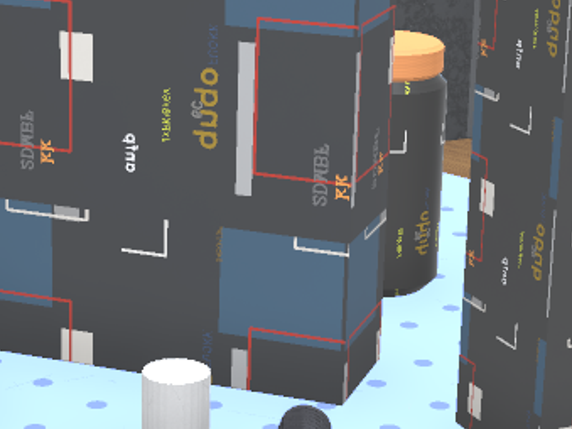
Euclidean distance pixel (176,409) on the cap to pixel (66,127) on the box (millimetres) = 139
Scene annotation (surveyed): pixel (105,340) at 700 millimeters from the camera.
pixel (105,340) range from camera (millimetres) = 700
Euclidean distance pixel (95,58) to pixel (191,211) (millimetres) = 69
